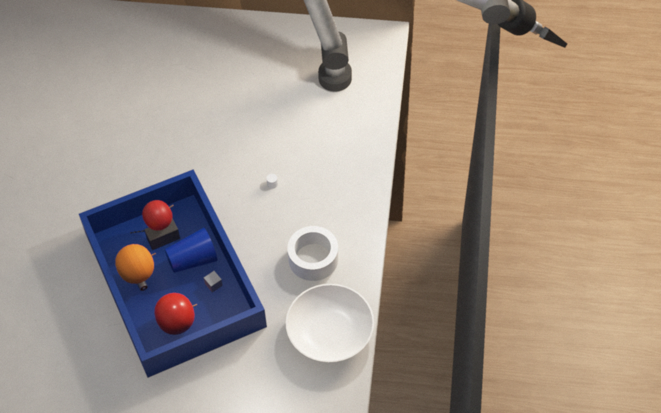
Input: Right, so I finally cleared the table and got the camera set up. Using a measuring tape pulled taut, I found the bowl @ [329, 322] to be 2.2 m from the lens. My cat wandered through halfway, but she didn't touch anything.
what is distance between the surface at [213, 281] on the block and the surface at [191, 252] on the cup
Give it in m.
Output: Approx. 0.07 meters.
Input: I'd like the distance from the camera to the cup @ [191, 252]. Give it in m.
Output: Approx. 2.22 meters.
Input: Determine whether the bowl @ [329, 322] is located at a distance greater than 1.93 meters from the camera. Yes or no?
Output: Yes.
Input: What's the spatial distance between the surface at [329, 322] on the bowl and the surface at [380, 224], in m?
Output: Approx. 0.23 meters.
